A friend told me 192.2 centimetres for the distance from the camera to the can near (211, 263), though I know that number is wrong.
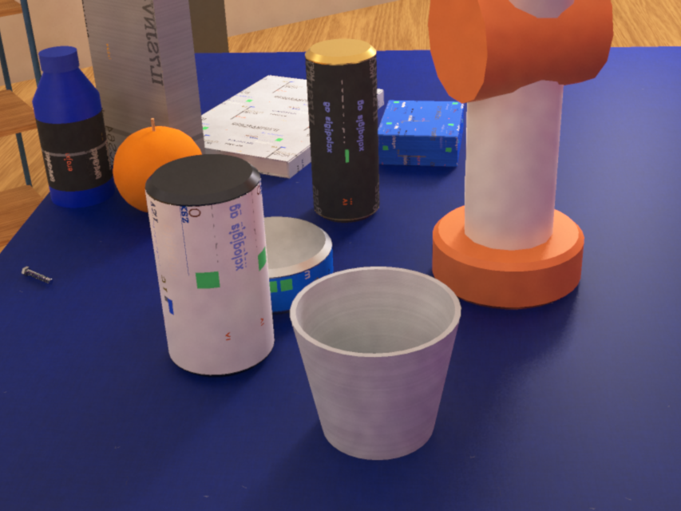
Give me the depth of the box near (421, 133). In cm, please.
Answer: About 85.1 centimetres.
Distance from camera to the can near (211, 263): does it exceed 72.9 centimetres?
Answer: No.
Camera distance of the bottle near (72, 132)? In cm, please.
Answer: About 78.2 centimetres.
